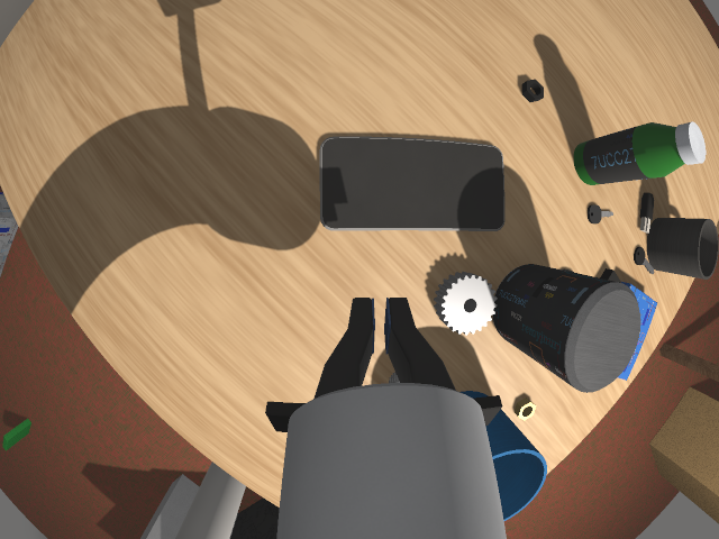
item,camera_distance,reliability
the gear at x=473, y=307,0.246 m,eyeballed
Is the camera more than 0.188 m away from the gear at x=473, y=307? Yep.
